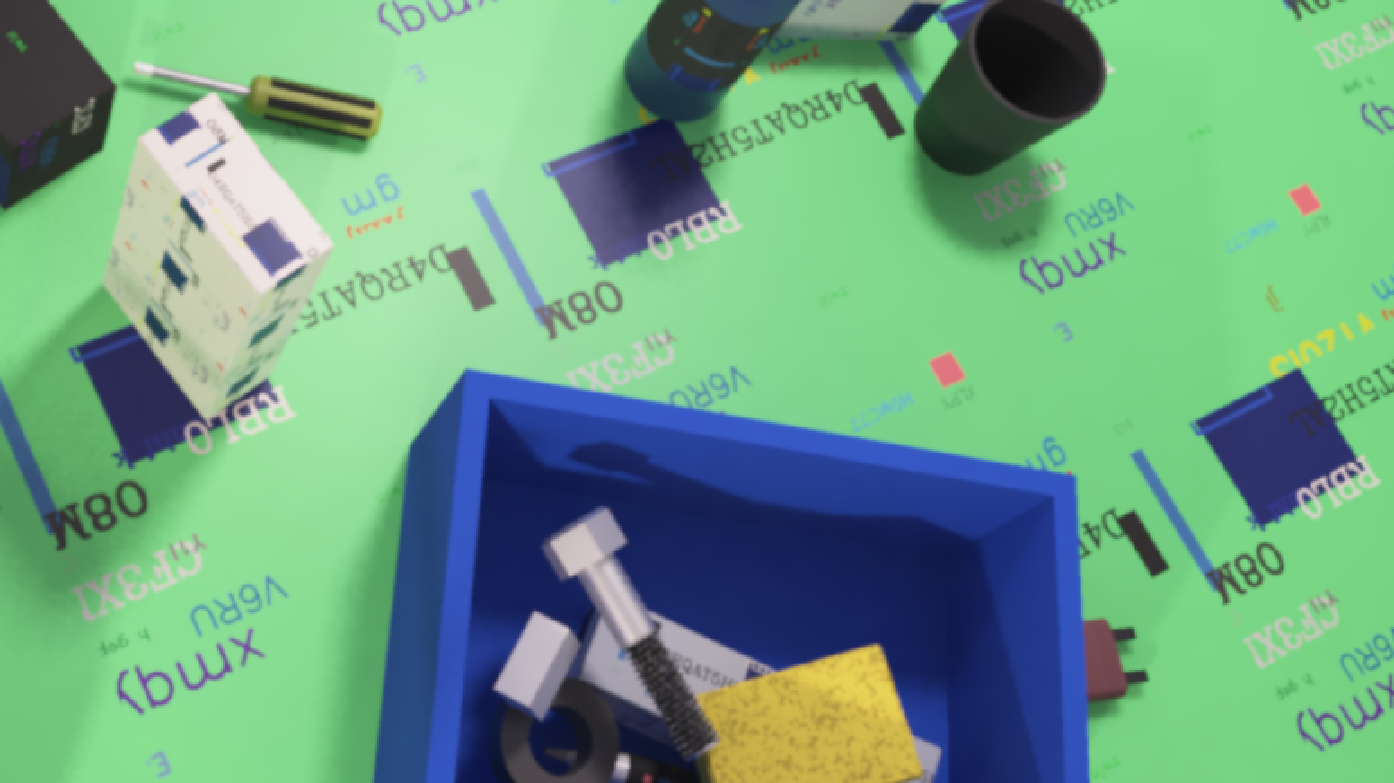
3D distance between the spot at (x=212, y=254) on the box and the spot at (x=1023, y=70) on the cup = 52.3 cm
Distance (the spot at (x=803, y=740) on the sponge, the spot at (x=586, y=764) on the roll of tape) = 10 cm
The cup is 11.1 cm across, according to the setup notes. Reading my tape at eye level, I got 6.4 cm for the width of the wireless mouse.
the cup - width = 11.1 cm
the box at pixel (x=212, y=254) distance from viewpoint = 90.9 cm
